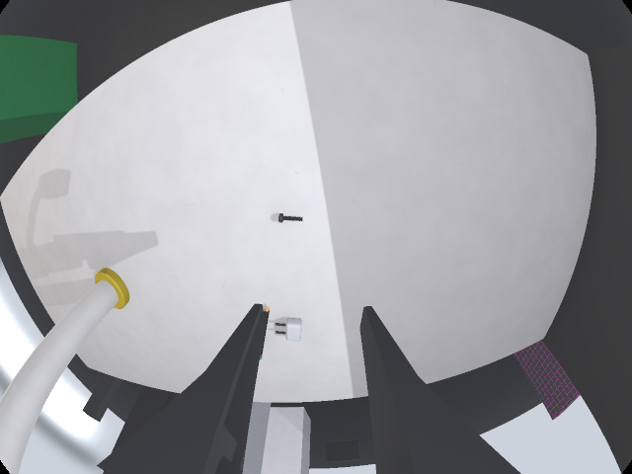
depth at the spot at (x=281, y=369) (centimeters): 43
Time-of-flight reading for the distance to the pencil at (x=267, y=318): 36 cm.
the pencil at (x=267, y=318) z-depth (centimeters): 36
